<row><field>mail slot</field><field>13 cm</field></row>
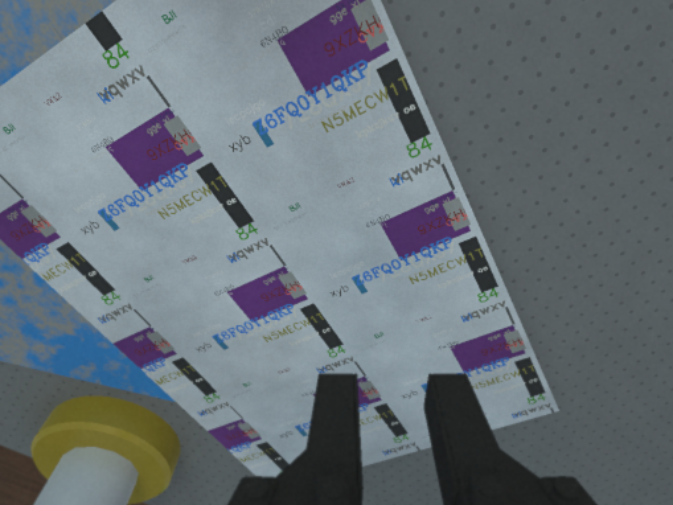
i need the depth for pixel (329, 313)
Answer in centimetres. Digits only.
24.1
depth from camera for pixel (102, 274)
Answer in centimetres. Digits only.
23.3
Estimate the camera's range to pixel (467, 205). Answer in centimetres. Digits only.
20.4
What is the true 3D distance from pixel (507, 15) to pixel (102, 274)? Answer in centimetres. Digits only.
21.8
